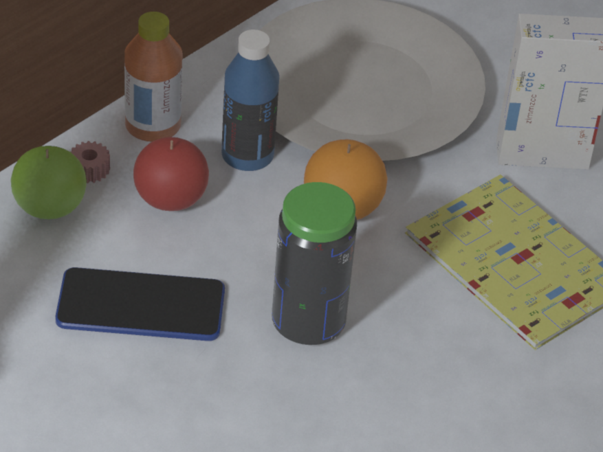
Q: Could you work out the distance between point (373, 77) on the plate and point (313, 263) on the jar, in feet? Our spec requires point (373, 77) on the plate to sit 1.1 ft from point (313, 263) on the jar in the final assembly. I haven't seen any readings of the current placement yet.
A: 1.3 ft
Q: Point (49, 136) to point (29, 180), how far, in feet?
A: 2.5 ft
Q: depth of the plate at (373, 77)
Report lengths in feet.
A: 6.9 ft
